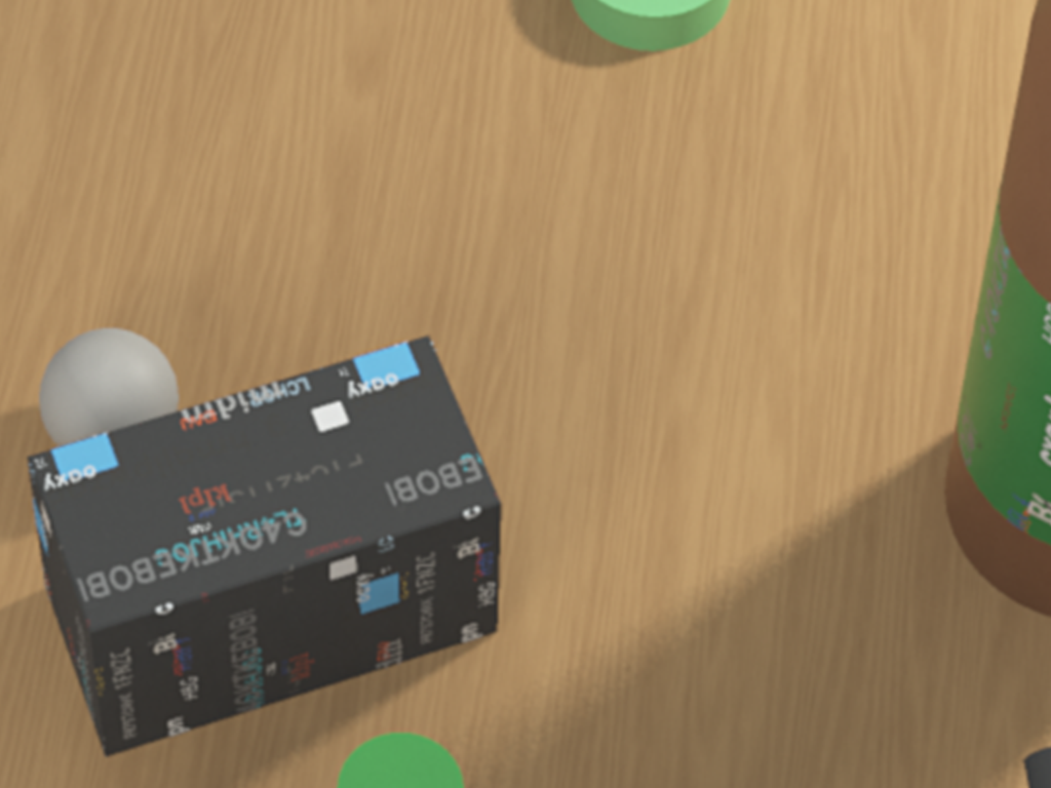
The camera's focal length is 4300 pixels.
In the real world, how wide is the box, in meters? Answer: approximately 0.13 m
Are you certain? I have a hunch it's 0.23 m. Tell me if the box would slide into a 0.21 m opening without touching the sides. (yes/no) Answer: yes
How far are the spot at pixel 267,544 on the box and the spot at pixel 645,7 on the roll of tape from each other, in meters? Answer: approximately 0.27 m
